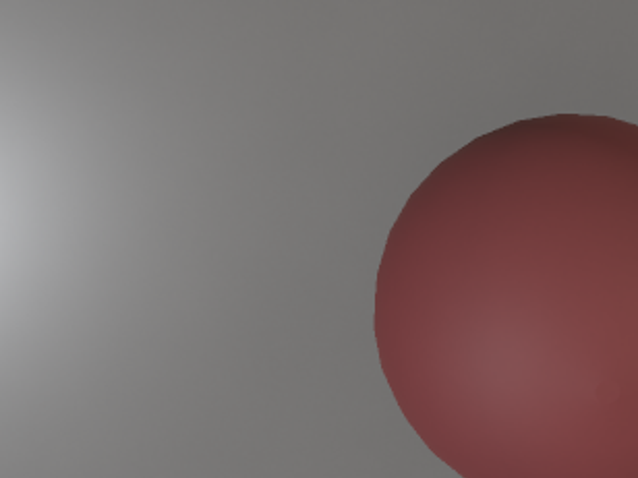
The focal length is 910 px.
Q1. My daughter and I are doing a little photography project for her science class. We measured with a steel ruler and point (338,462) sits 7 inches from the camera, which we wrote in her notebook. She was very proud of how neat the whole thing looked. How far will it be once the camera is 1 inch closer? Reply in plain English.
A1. Going by the figure you gave, it's 6 inches.

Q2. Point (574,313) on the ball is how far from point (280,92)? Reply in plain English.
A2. Straight line: 3 inches.

